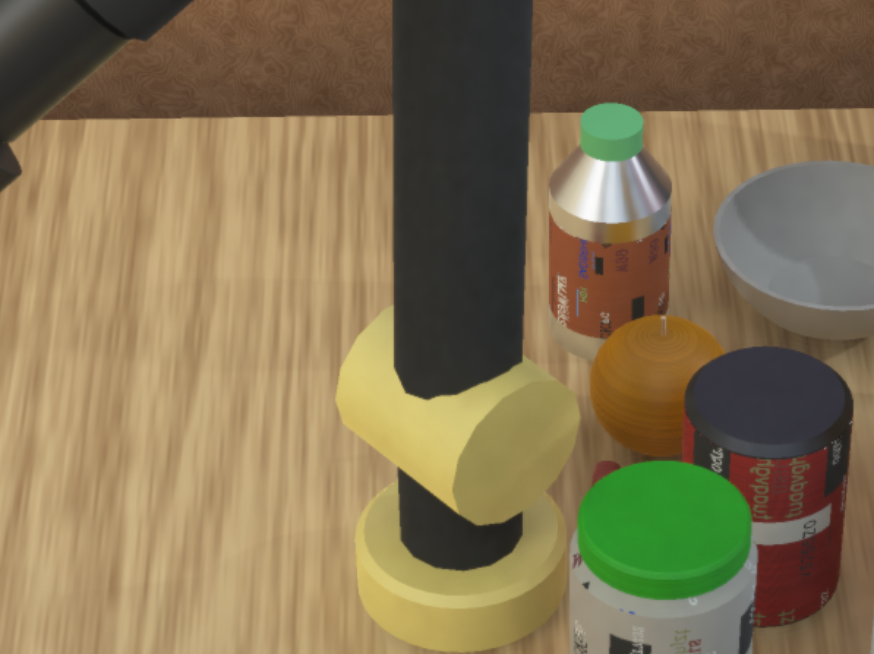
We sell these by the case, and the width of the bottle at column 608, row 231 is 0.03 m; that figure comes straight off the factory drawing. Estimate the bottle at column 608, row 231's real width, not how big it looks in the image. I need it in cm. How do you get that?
Physical span ≈ 3.0 cm (as stated)
There's nothing to calculate: the width is 3.0 cm.
